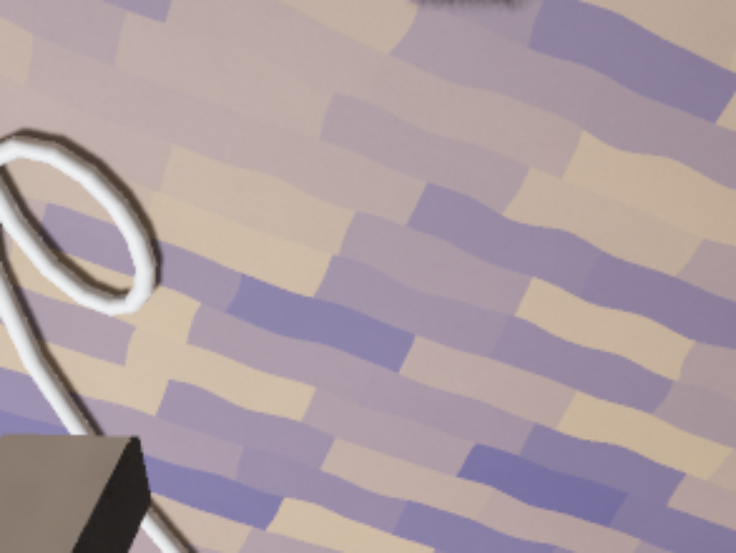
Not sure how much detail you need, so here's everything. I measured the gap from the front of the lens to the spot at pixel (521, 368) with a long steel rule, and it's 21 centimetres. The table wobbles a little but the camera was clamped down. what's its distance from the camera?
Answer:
That's given as 21 centimetres.
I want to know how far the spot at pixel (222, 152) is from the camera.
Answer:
The depth is 19.3 centimetres.
